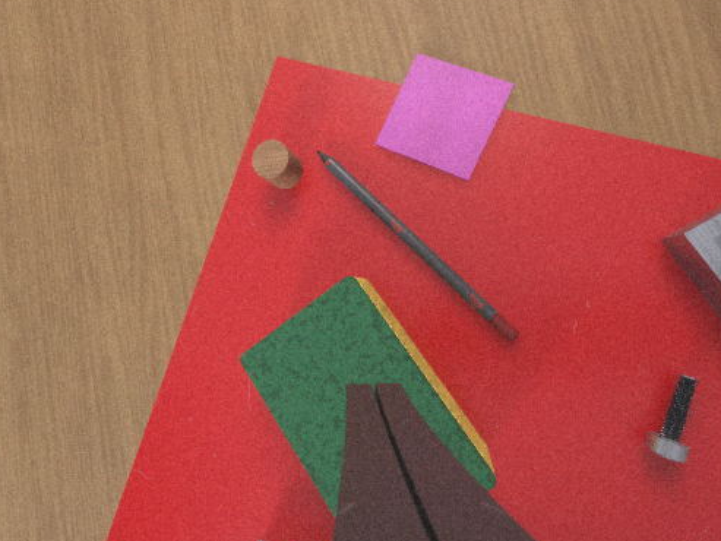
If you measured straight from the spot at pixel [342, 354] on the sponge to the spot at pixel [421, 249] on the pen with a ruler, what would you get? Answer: 6.9cm
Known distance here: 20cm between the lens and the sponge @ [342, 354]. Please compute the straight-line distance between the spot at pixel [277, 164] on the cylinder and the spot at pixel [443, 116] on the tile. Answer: 9.4cm
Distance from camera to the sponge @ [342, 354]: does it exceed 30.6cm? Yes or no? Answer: no
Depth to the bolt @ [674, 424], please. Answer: 20.2cm
